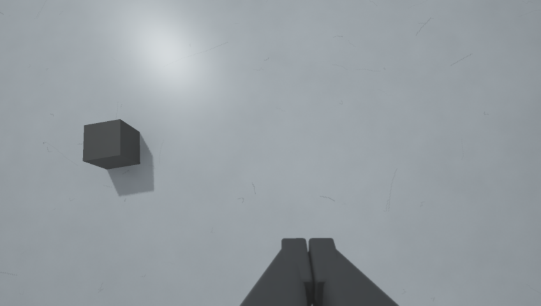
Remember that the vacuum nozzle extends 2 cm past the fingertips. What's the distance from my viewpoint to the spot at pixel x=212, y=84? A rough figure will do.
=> approximately 24 cm
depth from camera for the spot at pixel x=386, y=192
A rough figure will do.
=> approximately 20 cm
